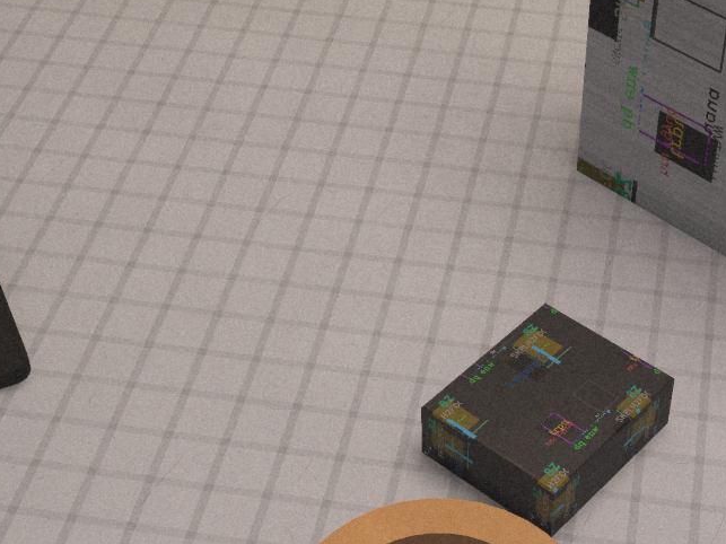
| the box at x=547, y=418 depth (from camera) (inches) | 23.9 |
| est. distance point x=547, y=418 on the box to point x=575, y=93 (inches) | 10.2 |
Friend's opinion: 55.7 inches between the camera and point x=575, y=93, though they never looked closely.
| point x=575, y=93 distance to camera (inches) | 32 |
